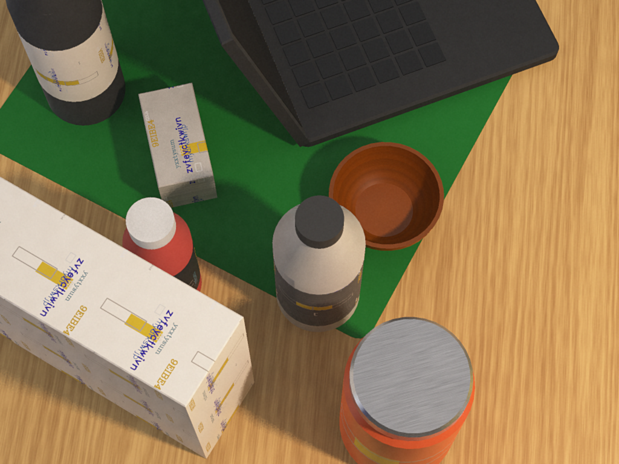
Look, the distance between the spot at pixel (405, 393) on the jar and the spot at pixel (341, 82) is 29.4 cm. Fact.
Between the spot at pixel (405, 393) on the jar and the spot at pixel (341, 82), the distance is 29.4 cm.
